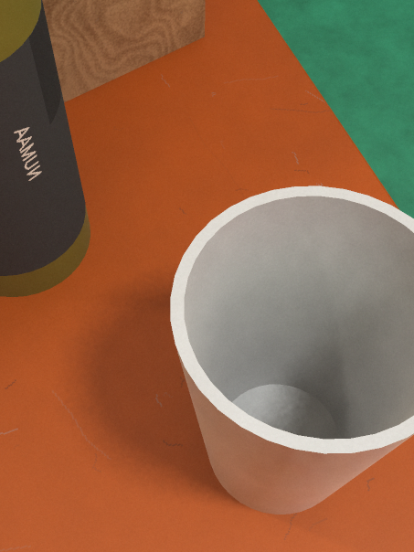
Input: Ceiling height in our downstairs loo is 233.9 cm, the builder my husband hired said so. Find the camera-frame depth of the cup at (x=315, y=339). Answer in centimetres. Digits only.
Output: 22
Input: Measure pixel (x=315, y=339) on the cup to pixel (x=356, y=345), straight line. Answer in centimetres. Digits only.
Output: 1.5
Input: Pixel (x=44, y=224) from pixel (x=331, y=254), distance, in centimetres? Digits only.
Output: 10
